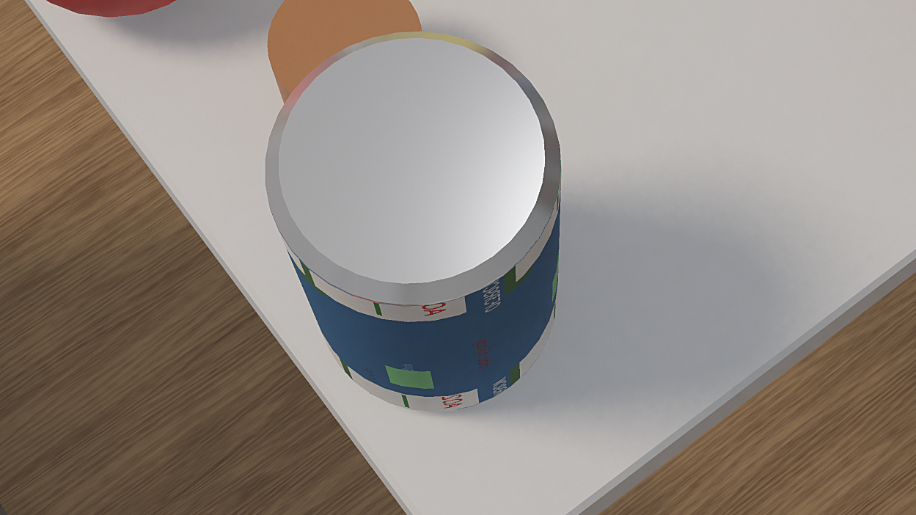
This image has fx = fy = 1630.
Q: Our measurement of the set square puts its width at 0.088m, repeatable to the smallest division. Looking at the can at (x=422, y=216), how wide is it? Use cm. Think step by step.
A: Depth: about 40.7 cm
Edges: (297, 274), (560, 163)
Span in the image = sqrt((560 - 297)^2 + (274 - 163)^2) = 285 px
Actual span = depth * span in the image / focal length = 40.7 * 285 / 1630 = 7.1 cm
